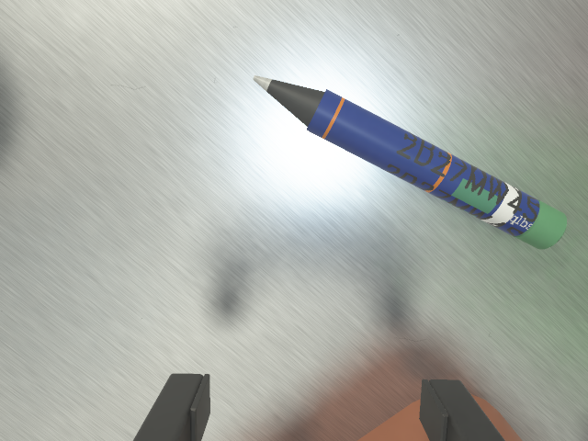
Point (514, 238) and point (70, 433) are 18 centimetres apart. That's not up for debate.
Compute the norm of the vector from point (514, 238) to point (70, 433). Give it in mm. 180 mm
